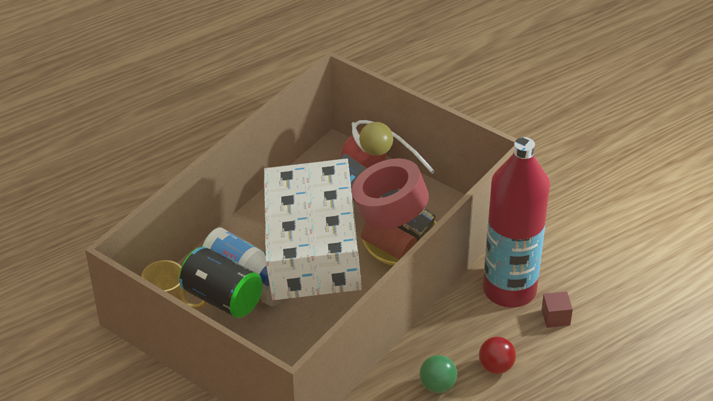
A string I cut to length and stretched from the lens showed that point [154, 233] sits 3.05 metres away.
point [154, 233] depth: 3.05 metres
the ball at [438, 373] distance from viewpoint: 2.87 metres
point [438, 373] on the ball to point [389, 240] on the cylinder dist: 0.37 metres
